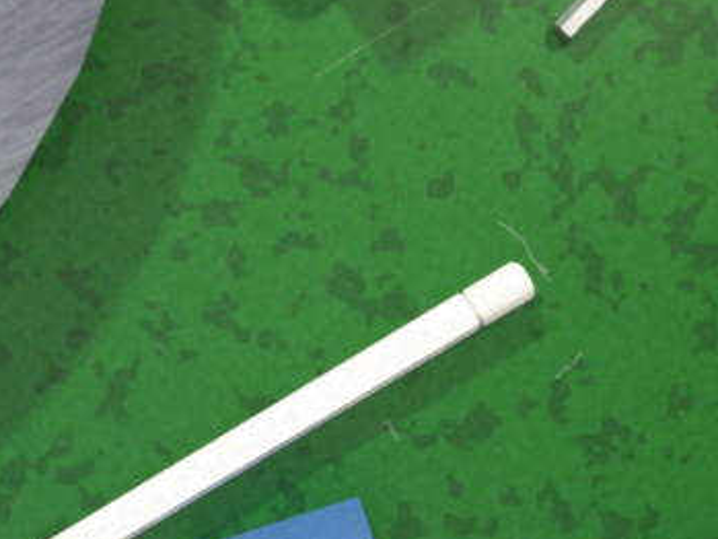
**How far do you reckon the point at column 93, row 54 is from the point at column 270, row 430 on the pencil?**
0.075 m.

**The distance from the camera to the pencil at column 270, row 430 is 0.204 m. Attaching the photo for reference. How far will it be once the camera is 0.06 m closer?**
0.144 m.

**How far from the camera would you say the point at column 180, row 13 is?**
0.199 m.

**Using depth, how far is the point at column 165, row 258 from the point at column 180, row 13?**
0.044 m.

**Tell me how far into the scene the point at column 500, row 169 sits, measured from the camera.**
0.21 m.

